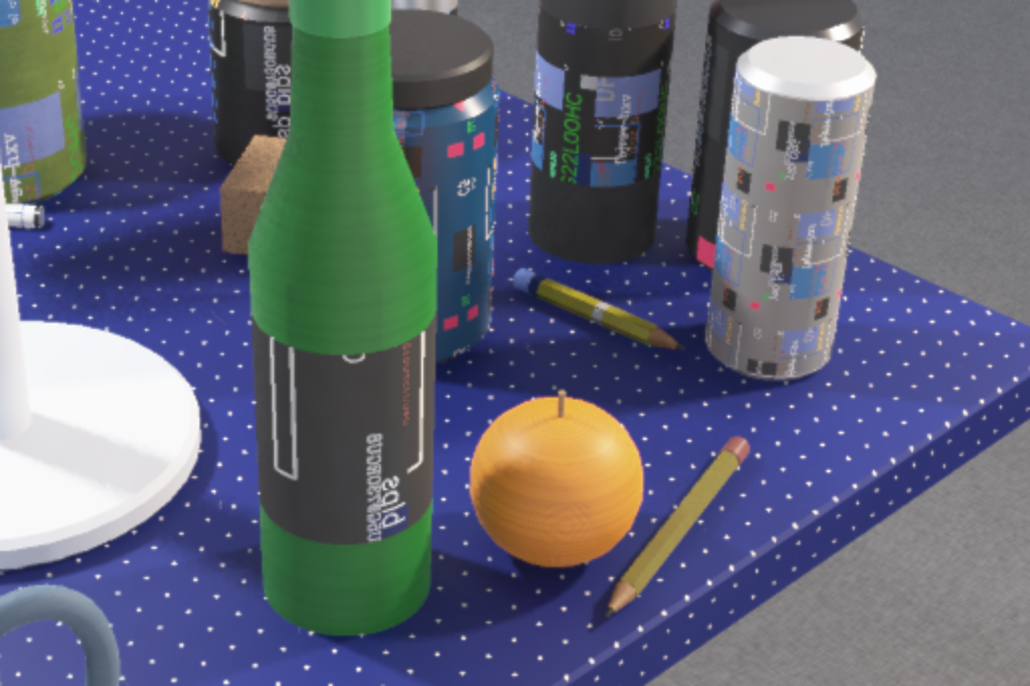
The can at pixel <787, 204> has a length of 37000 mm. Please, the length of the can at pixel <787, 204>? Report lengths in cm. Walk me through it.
37000 mm can't be right, so I'll go by the picture.
Distance ≈ 75.7 cm
Edges: (767, 378), (810, 37)
Size in the image = sqrt((810 - 767)^2 + (378 - 37)^2) = 344 px
Focal length ≈ 1880 px
Real size = distance * size in the image / focal length = 75.7 * 344 / 1880 = 13.9 cm
